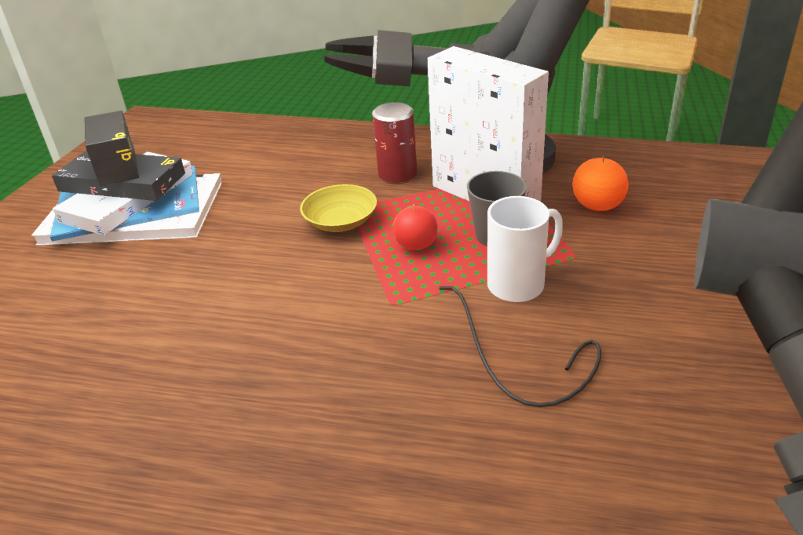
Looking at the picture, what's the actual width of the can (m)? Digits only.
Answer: 0.064
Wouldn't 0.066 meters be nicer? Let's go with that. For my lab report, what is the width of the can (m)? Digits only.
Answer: 0.064
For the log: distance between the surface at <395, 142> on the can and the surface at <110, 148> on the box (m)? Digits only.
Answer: 0.405
